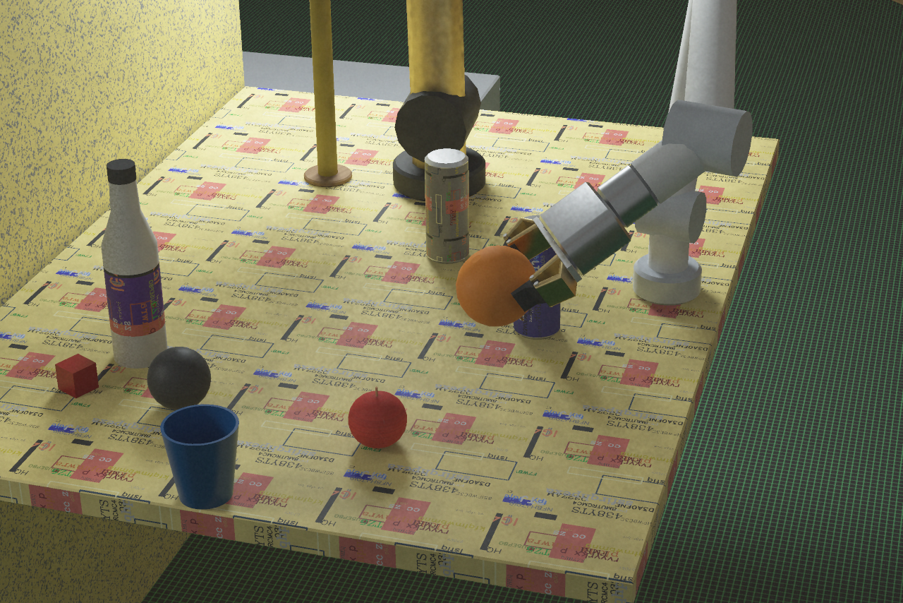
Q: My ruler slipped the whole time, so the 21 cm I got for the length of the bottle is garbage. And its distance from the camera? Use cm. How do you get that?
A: Actual size: about 23.7 cm
Endpoints: (119, 158), (142, 367)
Size in the image = sqrt((142 - 119)^2 + (367 - 158)^2) = 210 px
Focal length: about 1740 px
Distance from the camera = focal length * actual size / size in the image = 1740 * 23.7 / 210 = 196.4 cm
